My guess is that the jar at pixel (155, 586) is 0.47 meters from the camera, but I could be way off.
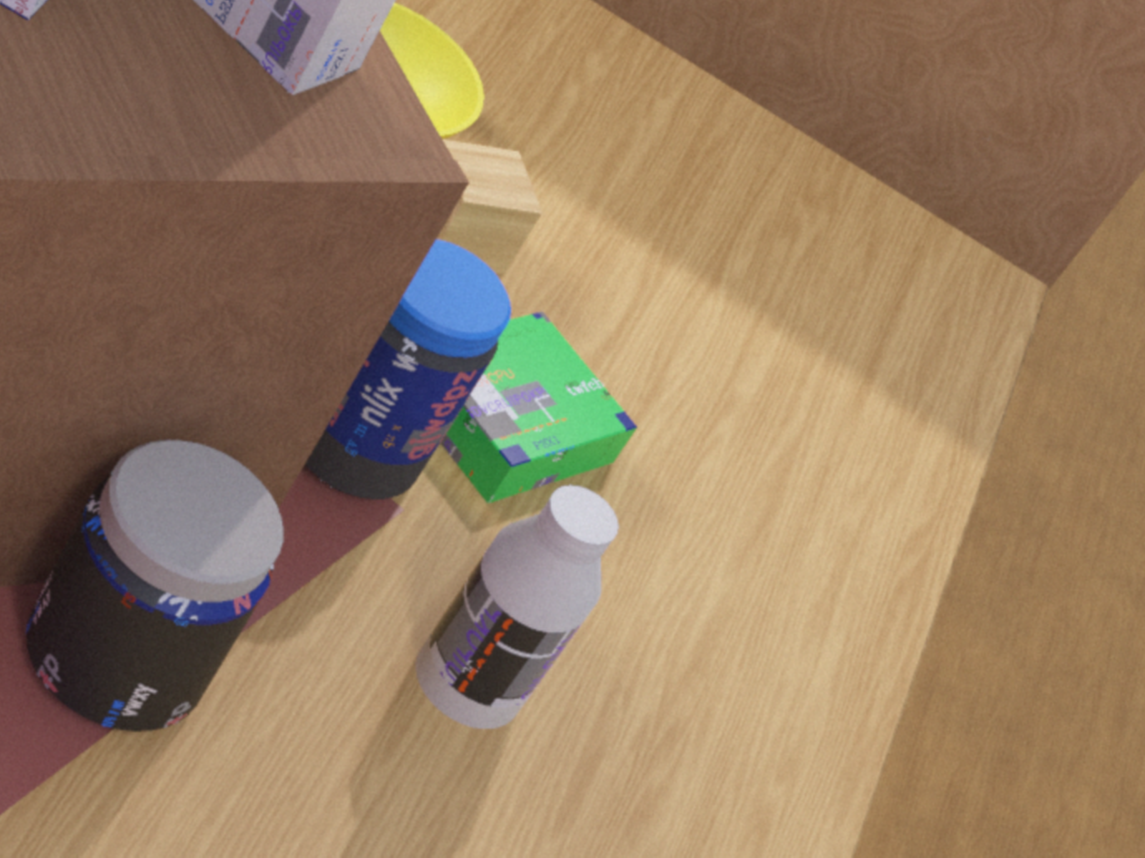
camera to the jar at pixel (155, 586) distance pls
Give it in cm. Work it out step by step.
Real size ≈ 7.2 cm
Endpoints: (72, 536), (237, 635)
Size in the image = sqrt((237 - 72)^2 + (635 - 536)^2) = 192 px
Focal length ≈ 2780 px
Depth = focal length * real size / size in the image = 2780 * 7.2 / 192 = 104.2 cm
